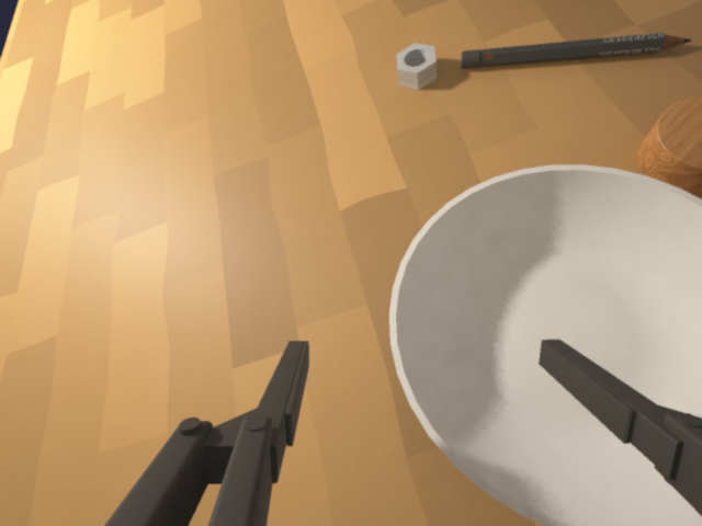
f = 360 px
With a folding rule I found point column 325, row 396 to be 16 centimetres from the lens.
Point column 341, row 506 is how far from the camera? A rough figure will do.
Seen from the camera, point column 341, row 506 lies at a depth of 14 centimetres.

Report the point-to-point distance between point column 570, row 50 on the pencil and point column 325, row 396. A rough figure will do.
Point column 570, row 50 on the pencil and point column 325, row 396 are 22 centimetres apart.

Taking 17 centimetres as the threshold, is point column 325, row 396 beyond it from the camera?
no

